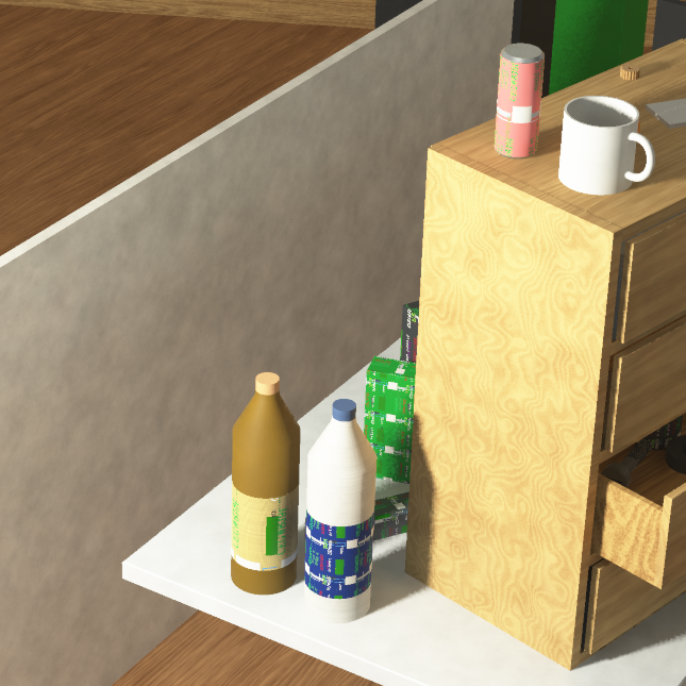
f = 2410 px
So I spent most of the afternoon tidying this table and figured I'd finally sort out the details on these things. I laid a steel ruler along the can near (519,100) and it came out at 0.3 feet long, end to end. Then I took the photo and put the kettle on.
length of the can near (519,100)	0.3 feet
